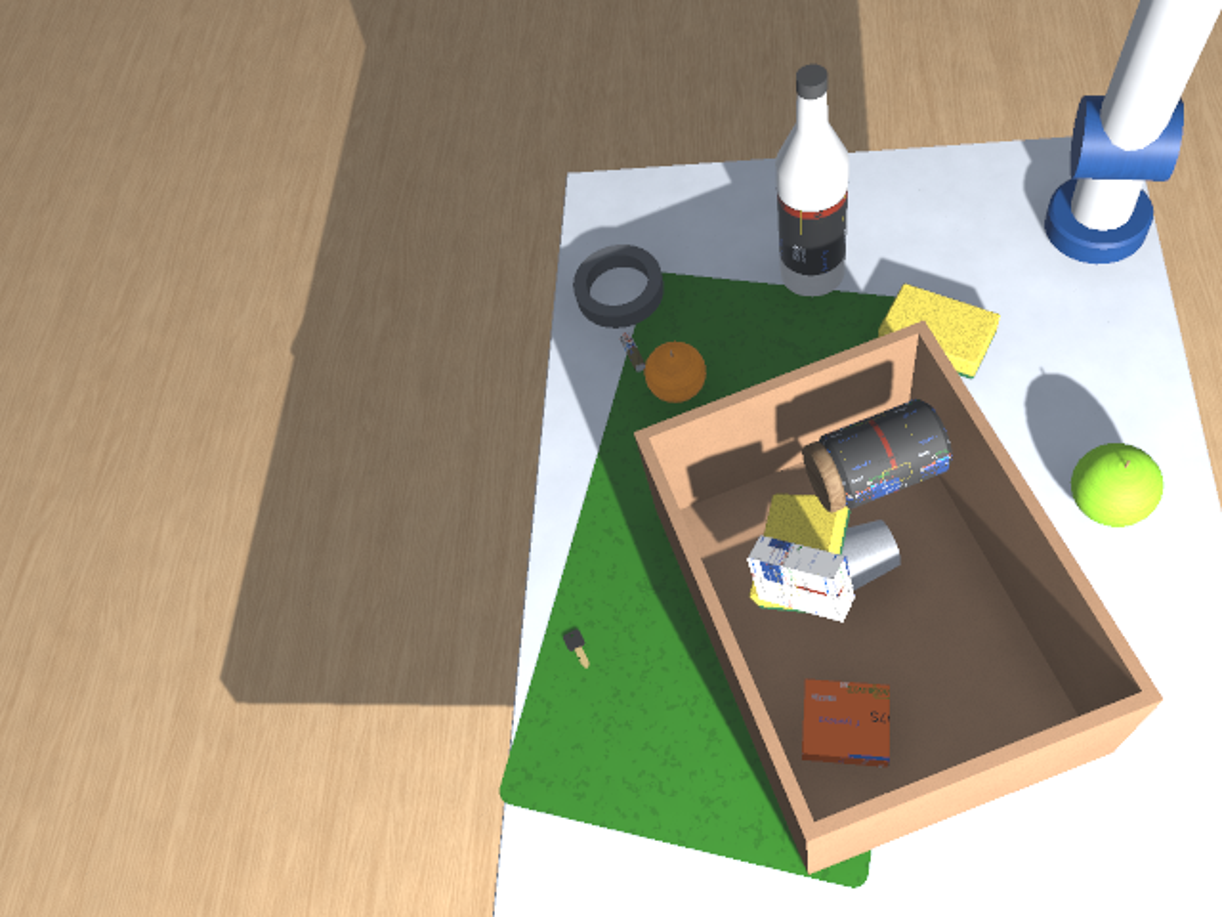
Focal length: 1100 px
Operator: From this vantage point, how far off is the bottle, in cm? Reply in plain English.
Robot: About 114.3 centimeters.
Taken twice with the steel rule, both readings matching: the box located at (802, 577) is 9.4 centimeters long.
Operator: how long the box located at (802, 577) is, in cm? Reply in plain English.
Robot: Based on your figure, 9.4 centimeters.
